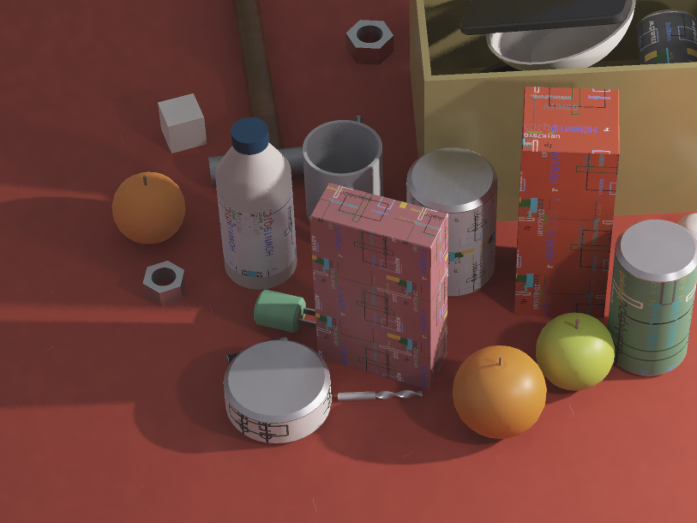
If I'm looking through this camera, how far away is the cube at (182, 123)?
Around 1.9 metres

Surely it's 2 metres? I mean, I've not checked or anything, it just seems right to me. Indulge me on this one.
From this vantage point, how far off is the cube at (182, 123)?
Around 1.9 metres

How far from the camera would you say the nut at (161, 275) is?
Around 1.82 metres

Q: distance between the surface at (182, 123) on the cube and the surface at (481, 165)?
Around 0.3 metres

